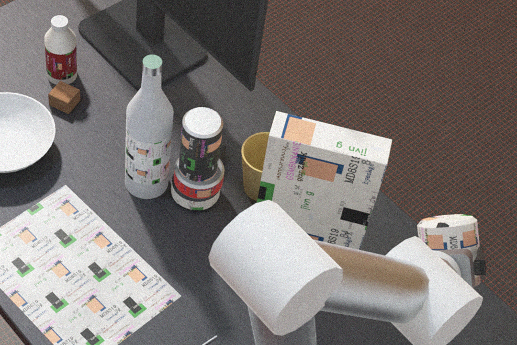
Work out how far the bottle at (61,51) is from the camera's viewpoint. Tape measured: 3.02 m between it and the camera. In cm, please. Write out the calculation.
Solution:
Depth ≈ 302.0 cm (from the question)
Answer: 302.0 cm
